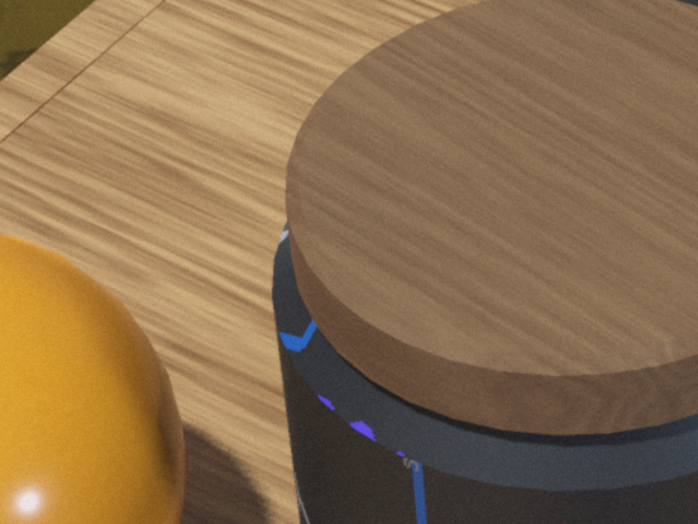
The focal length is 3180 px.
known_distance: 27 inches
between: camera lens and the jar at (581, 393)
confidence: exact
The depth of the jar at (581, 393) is 27 inches.
